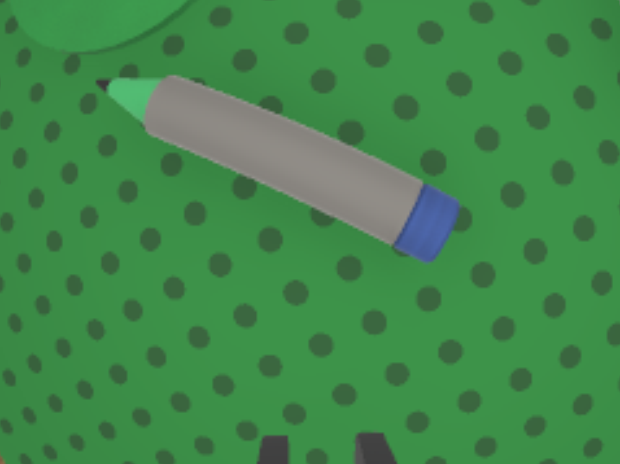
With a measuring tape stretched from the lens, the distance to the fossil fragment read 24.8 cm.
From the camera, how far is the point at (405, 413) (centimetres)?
About 13.6 cm from the camera.
